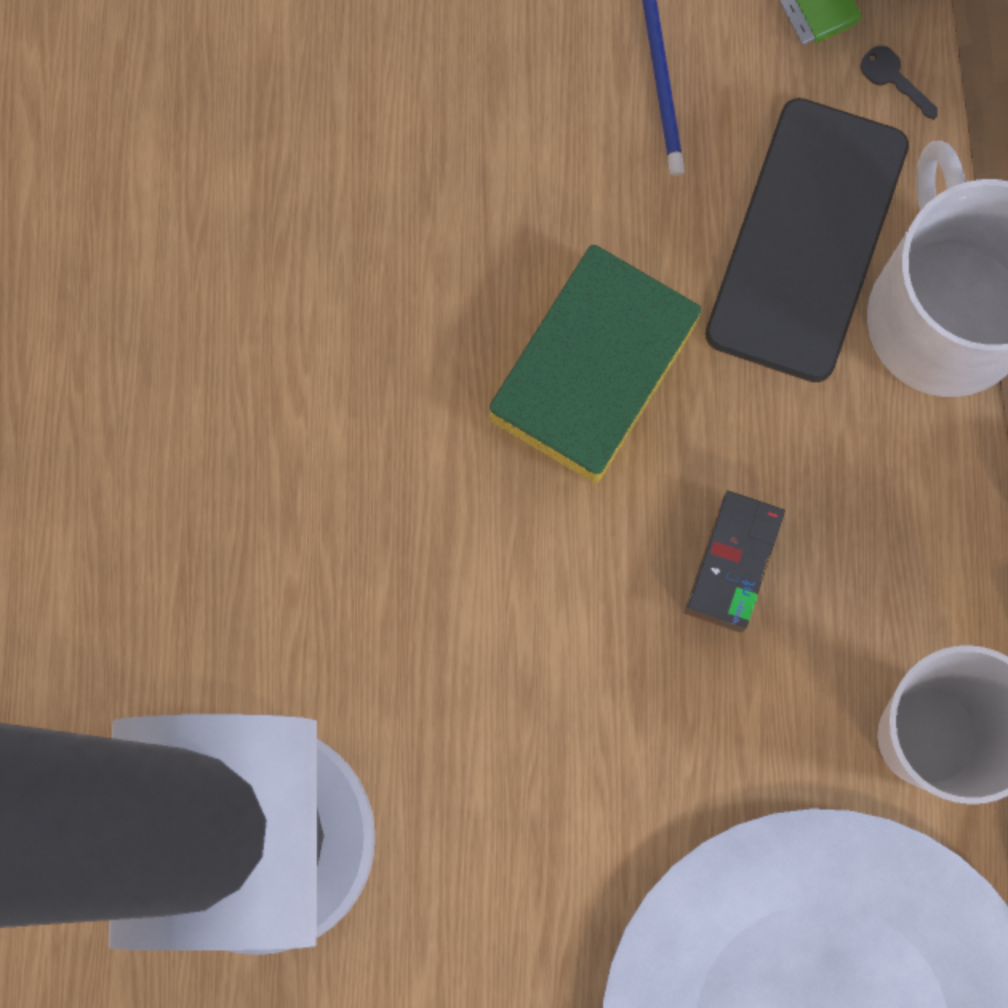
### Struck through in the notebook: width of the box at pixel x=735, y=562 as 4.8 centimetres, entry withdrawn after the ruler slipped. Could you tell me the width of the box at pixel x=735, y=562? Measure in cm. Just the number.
3.3

